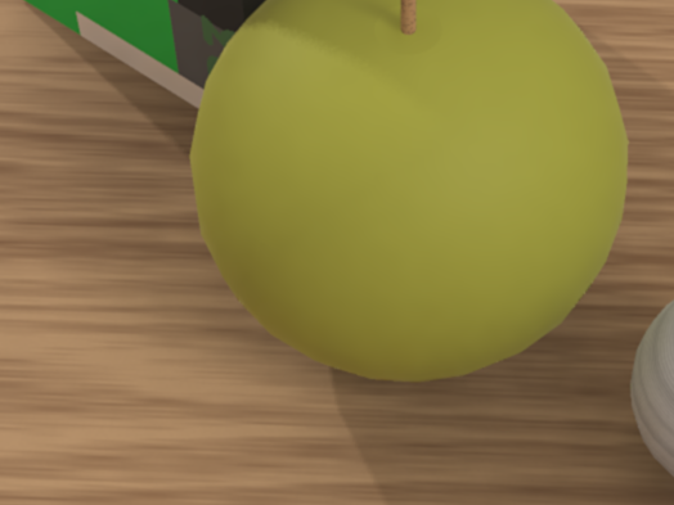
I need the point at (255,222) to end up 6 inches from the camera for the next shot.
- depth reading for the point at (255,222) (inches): 13
